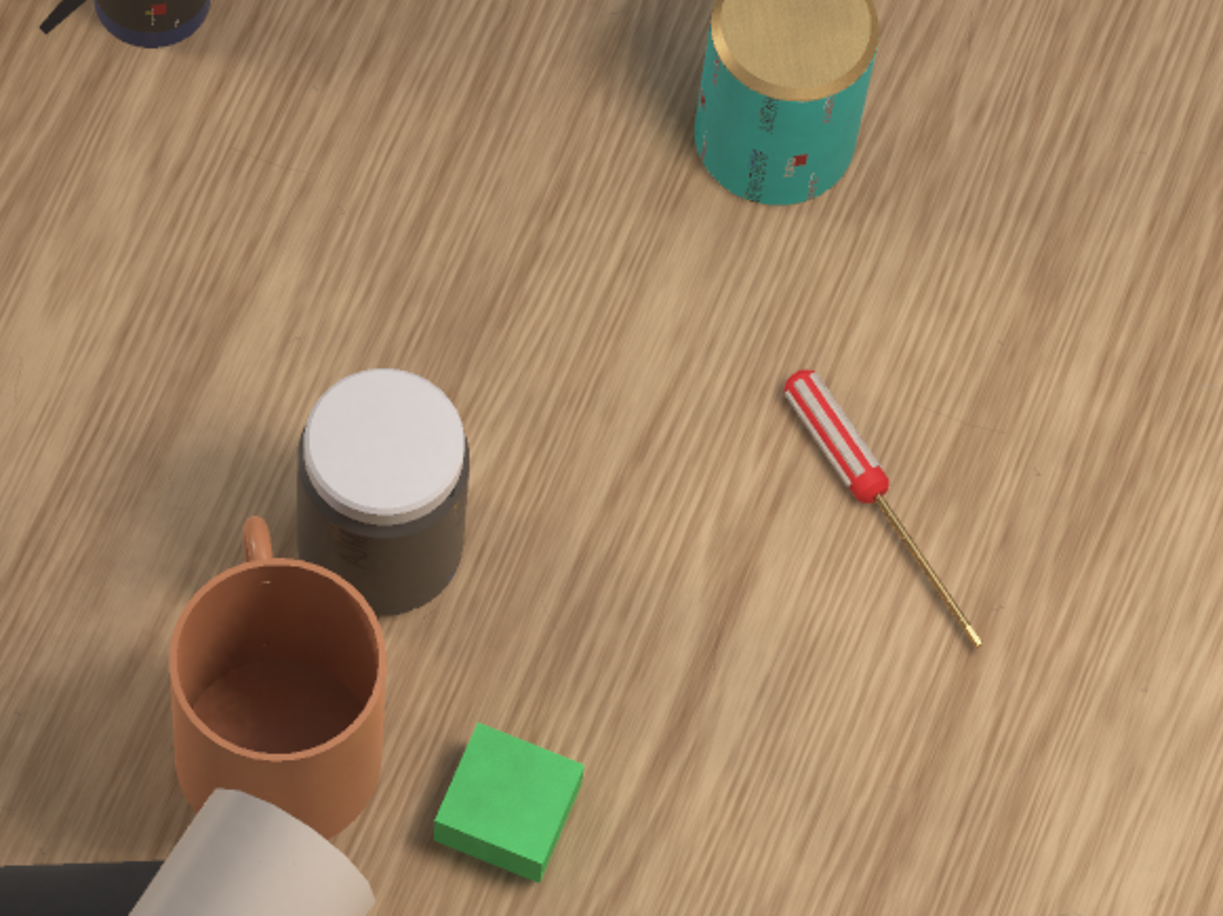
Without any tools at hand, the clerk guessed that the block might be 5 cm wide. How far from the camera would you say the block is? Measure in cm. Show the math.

Actual span ≈ 5.0 cm
Edges: (453, 780), (562, 824)
Span in pixels = √((562 − 453)² + (824 − 780)²) = 118 px
Focal length ≈ 4990 px
Distance = focal length × actual span / span in pixels = 4990 × 5.0 / 118 = 211.4 cm
